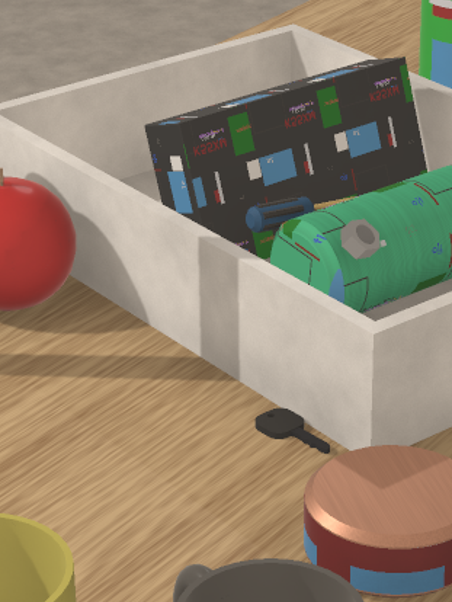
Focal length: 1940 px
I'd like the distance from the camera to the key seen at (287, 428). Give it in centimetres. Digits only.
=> 101.5
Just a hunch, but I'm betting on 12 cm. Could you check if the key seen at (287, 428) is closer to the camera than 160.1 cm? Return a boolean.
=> True
